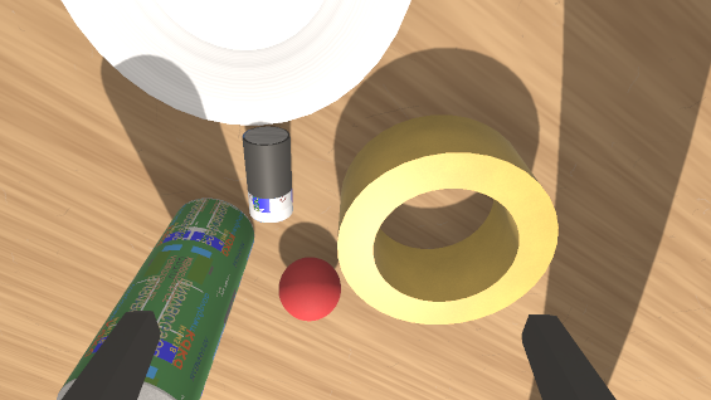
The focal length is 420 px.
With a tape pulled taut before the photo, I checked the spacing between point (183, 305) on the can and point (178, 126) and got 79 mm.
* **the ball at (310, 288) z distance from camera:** 194 mm
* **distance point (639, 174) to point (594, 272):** 57 mm
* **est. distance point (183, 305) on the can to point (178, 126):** 79 mm
